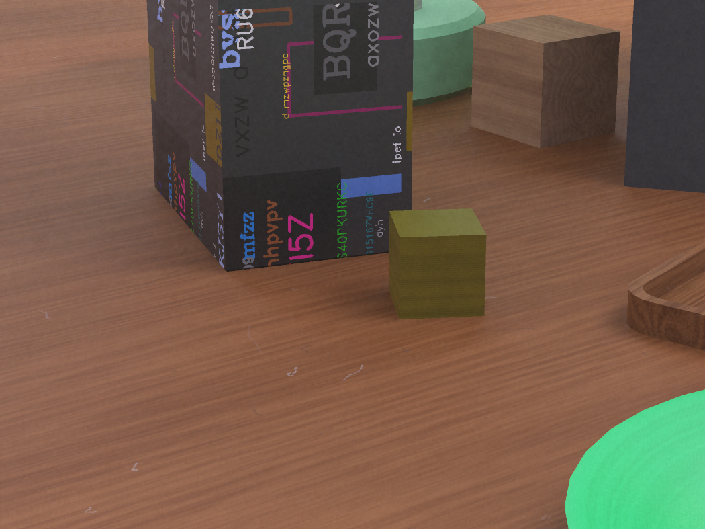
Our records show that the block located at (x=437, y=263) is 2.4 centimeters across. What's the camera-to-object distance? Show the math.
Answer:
Real size ~ 2.4 cm, as given
Opposite edges: (389, 263), (485, 263)
Size in pixels = 485 - 389 = 96 px
Focal length ~ 1680 px
Distance = focal length * real size / size in pixels = 1680 * 2.4 / 96 = 42.0 cm
